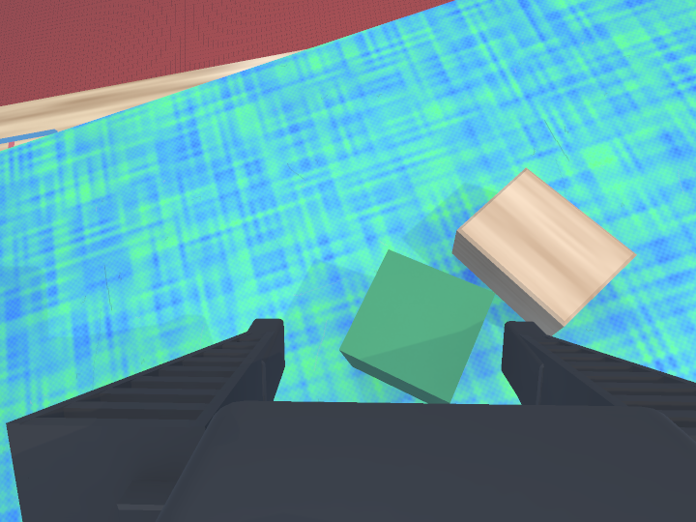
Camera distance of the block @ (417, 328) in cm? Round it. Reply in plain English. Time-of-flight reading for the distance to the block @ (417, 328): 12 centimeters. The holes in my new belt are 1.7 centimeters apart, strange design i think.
From what you told me, 12 centimeters.
